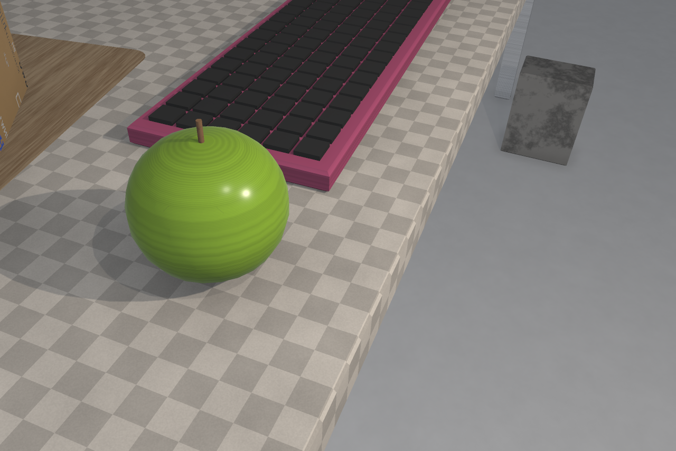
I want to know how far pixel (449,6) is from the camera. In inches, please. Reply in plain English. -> Seen from the camera, pixel (449,6) lies at a depth of 22.4 in.
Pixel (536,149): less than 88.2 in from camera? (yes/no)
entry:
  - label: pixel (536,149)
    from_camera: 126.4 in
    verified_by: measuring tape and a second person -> no
